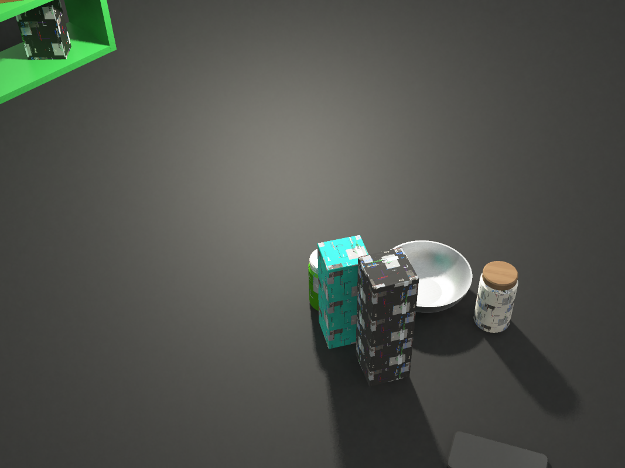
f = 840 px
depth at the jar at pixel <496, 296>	138 centimetres.
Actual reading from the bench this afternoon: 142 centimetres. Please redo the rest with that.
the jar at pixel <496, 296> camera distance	142 centimetres.
